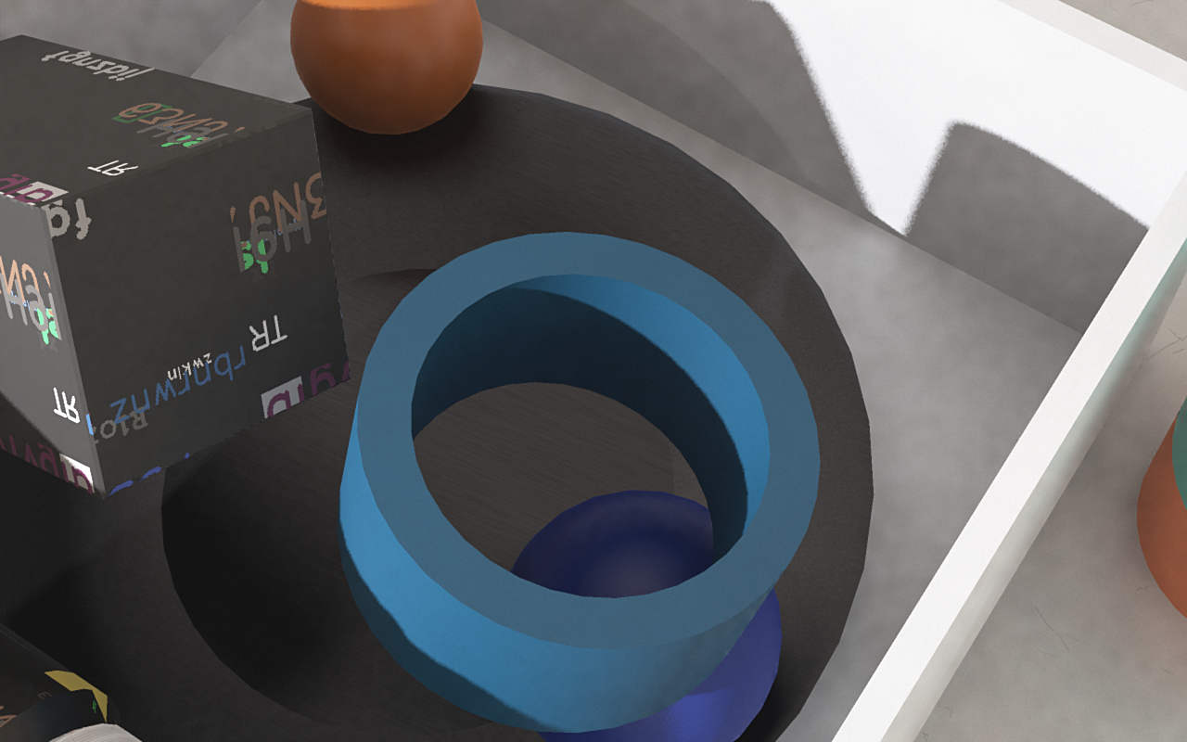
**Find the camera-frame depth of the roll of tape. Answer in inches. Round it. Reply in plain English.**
The camera is 18 in from the roll of tape.

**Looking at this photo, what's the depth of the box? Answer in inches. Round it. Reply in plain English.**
I'd estimate 16 in.

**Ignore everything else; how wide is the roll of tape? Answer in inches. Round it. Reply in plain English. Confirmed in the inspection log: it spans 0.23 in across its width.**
It looks closer to 4 in, so I'd double-check that 0.23 in.

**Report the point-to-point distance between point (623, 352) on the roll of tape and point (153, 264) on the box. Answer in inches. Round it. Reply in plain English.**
The distance is about 4 in.

